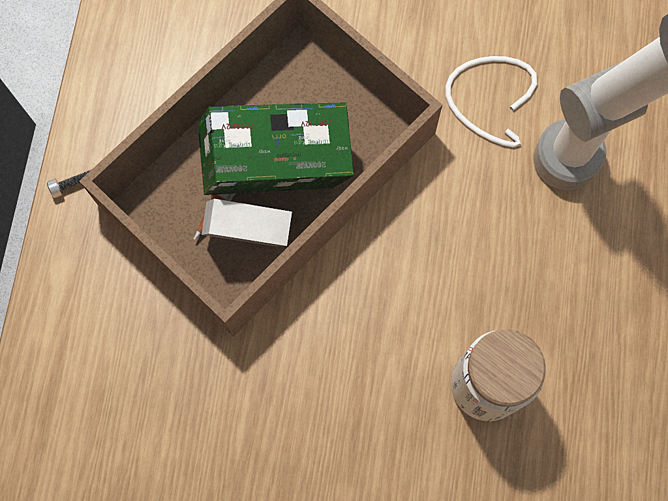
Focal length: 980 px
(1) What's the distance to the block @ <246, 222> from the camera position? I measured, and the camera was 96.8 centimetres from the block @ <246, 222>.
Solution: 96.8 centimetres.
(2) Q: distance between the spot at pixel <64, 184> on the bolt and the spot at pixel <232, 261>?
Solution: 19.9 centimetres.
